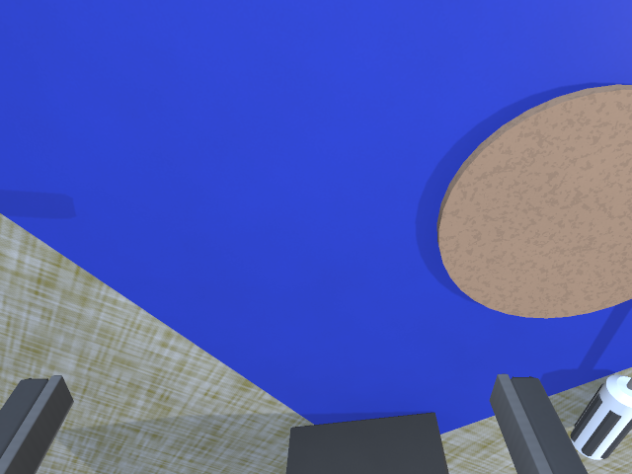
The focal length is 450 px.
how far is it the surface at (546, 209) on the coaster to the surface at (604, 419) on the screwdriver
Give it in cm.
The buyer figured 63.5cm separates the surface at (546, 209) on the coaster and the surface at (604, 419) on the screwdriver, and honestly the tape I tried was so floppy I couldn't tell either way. 11.4cm
